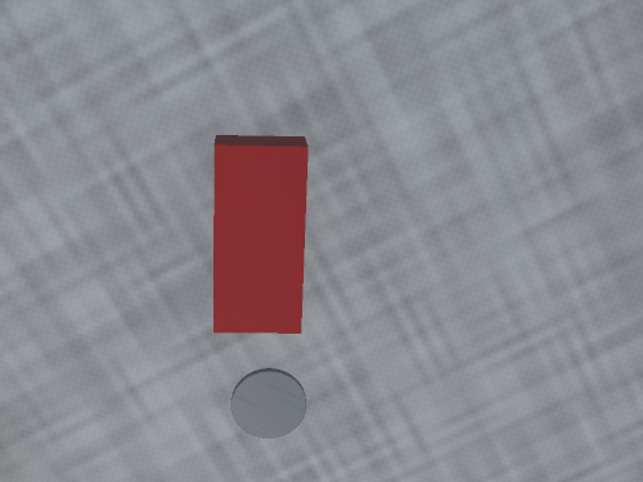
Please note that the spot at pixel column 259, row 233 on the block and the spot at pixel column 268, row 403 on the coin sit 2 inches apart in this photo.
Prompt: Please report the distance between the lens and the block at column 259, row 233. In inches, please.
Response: around 7.7 inches

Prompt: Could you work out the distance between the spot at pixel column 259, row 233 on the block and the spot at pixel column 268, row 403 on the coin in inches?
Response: 2 inches

